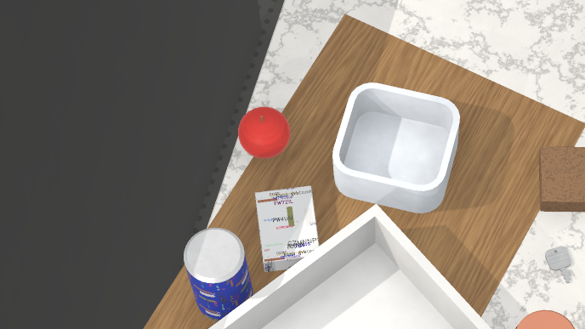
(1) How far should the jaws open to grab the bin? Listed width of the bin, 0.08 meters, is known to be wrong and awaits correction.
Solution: The bin: about 0.14 meters.
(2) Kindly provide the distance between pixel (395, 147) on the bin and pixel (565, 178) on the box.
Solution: I'd say 0.21 meters.
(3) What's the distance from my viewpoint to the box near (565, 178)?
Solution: The depth is 1.8 meters.
